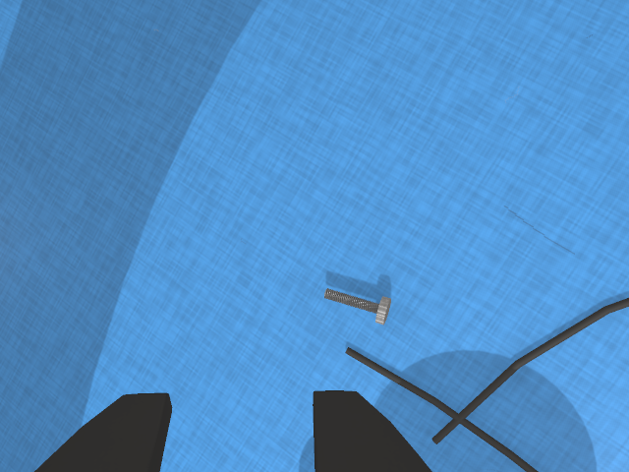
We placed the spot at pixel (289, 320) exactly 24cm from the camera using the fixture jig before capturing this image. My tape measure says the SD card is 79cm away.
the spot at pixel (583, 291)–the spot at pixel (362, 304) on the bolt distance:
9cm
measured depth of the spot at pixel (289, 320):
24cm
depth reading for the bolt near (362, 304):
22cm
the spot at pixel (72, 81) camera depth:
28cm
